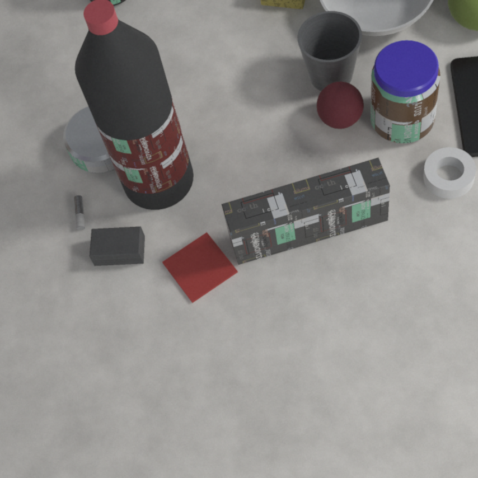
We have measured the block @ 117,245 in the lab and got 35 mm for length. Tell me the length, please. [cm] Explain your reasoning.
Actual size = 3.5 cm, as given
There's nothing to calculate: the length is 3.5 cm.
